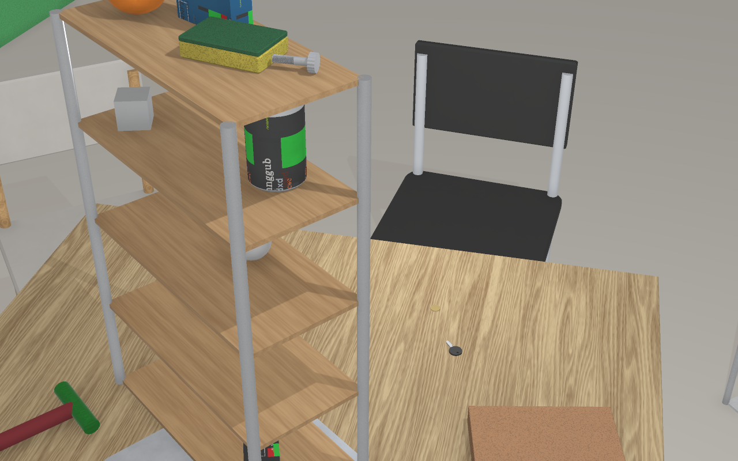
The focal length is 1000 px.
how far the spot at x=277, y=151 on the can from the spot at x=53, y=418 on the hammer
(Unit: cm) 64.7
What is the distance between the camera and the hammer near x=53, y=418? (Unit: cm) 154.8
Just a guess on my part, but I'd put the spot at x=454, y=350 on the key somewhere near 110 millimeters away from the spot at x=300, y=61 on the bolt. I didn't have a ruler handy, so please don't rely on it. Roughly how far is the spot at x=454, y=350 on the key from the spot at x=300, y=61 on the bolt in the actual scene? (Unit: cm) 73.8
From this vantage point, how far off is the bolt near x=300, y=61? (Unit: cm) 113.7
